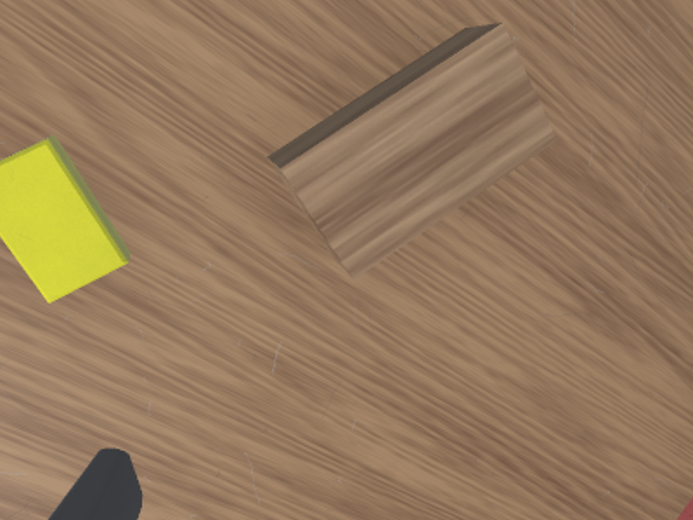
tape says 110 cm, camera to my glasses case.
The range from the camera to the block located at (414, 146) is 22.7 cm.
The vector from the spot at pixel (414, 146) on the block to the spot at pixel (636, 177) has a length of 11.9 cm.
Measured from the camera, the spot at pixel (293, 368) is 27.1 cm away.
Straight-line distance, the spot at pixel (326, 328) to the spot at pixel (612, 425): 15.3 cm.
